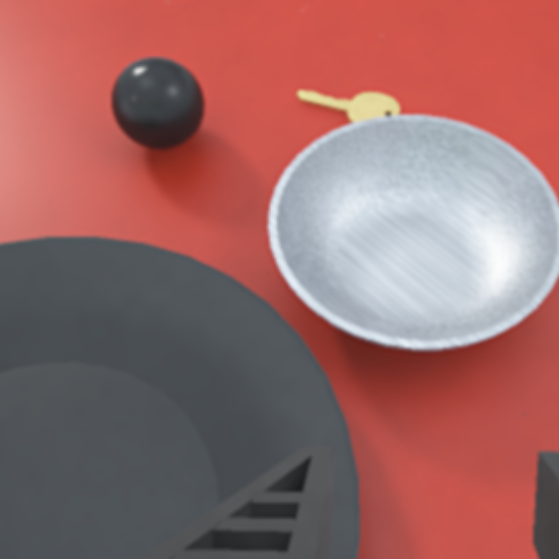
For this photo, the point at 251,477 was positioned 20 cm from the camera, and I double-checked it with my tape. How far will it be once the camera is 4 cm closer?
Going by the figure you gave, it's 16 cm.
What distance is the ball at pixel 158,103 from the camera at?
25.2 cm.
